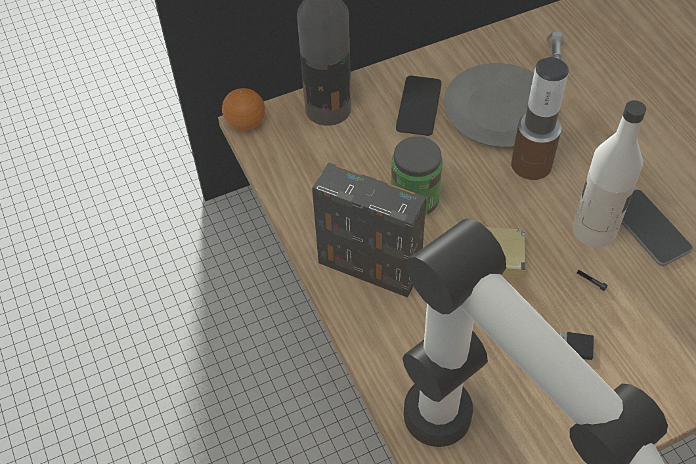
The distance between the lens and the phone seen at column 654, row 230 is 60.7 inches.
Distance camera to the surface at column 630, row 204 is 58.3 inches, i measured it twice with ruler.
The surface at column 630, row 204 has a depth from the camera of 58.3 inches.
